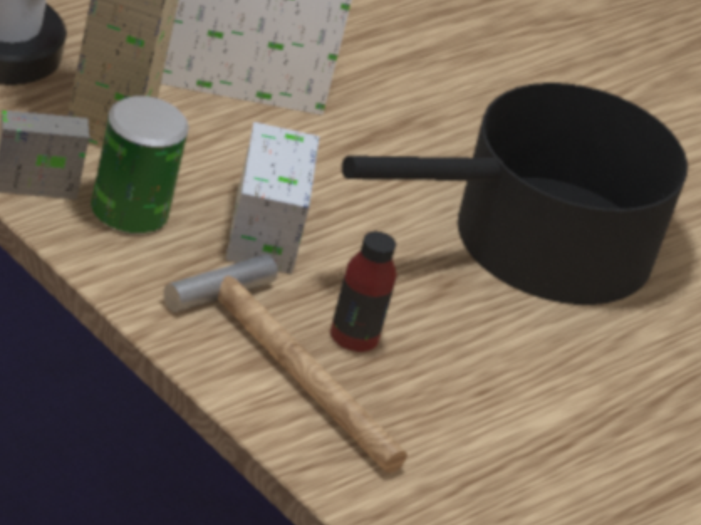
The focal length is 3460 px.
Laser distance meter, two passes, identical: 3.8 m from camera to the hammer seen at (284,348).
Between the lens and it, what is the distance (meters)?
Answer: 3.8 metres
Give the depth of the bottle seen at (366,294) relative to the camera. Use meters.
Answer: 3.82 metres
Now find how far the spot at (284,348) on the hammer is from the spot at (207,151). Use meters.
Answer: 0.39 metres
